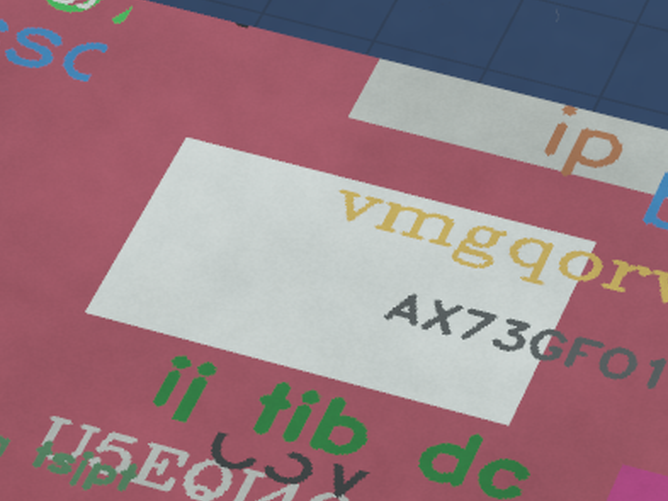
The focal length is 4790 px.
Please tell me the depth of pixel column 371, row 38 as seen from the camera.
200.8 cm
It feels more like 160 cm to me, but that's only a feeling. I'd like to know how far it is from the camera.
200.8 cm
